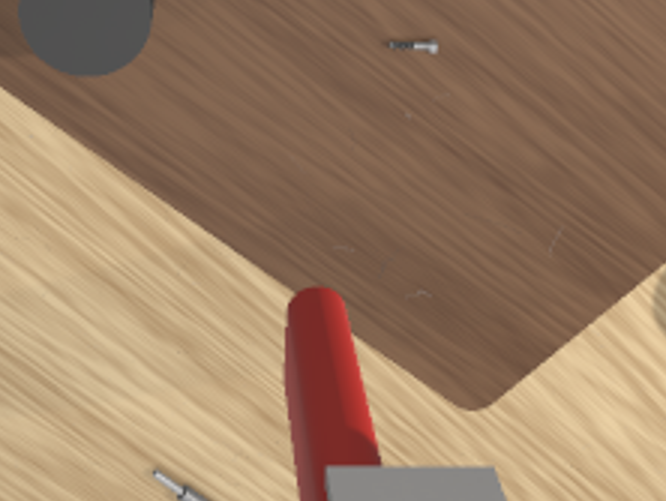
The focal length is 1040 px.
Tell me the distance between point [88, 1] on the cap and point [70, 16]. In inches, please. 0.3 inches
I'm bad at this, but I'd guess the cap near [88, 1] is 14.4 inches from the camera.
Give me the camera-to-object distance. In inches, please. It's 13.8 inches away.
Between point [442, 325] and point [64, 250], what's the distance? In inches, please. Straight line: 6.7 inches.
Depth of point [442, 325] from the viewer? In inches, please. Depth: 19 inches.
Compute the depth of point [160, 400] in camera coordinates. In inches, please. It's roughly 19.4 inches from the lens.
